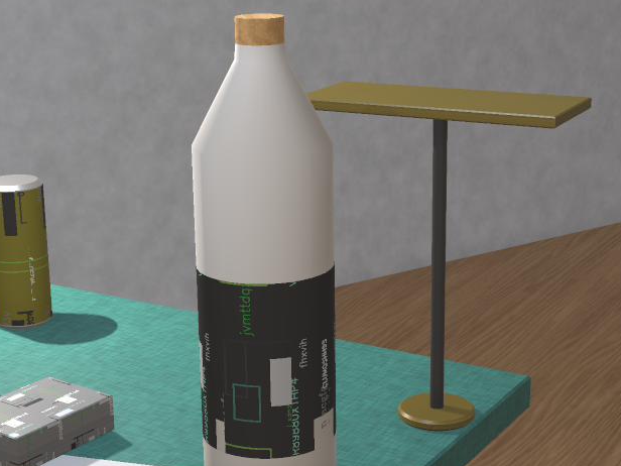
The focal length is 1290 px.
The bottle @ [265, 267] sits 78 cm from the camera.
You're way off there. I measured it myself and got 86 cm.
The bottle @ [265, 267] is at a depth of 86 cm.
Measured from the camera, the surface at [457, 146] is 446 cm away.
